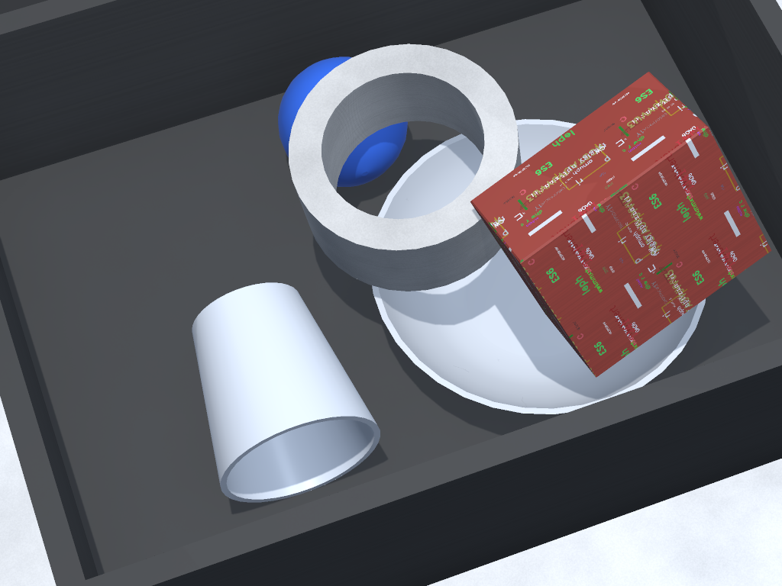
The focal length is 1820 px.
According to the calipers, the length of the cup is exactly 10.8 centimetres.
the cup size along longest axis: 10.8 centimetres.
